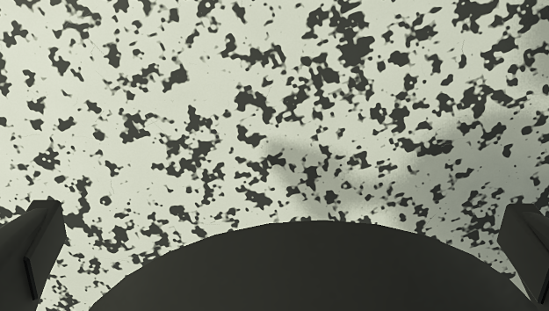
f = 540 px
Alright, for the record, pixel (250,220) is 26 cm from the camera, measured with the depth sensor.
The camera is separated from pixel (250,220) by 26 cm.
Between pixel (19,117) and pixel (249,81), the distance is 10 cm.
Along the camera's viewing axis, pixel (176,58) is 22 cm out.
